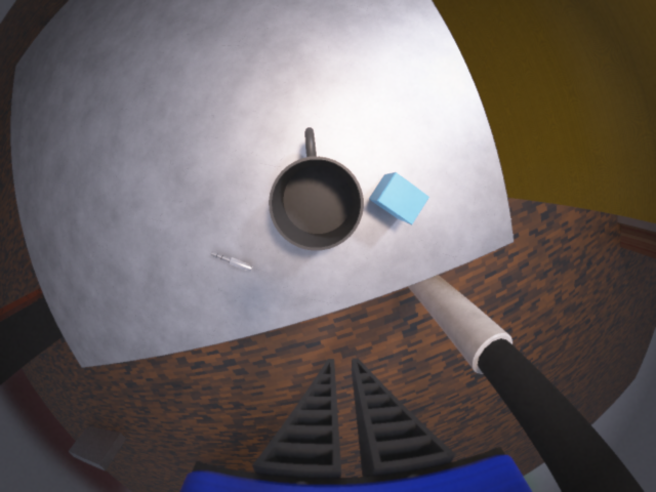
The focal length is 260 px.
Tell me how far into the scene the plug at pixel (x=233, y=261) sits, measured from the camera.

323 mm

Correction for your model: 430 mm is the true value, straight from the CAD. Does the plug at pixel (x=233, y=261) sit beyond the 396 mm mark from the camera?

Yes

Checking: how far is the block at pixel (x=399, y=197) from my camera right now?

351 mm

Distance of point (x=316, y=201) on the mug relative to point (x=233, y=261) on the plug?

179 mm

